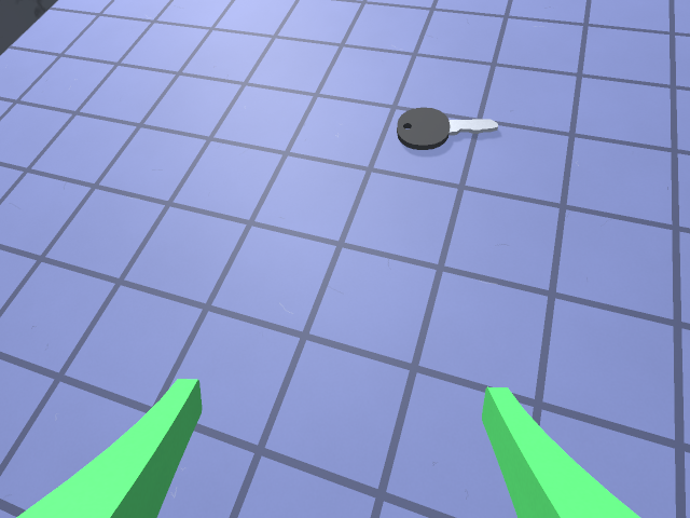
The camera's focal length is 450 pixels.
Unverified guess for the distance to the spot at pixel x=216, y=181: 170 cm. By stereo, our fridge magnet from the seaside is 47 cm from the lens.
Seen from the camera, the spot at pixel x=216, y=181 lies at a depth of 21.1 cm.
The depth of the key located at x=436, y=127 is 21.1 cm.
